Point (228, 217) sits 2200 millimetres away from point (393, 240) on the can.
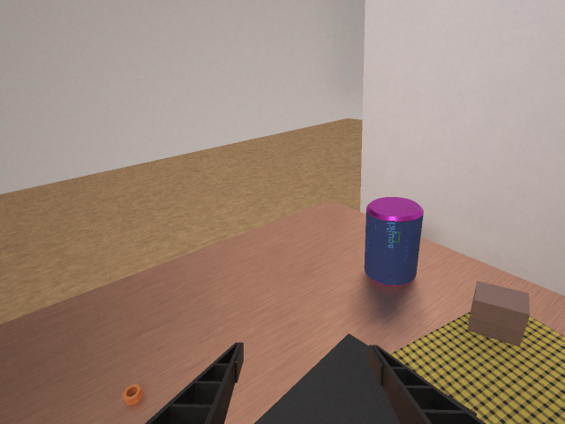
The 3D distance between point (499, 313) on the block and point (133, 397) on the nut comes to 391 millimetres.
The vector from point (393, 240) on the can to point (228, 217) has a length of 2200 millimetres.
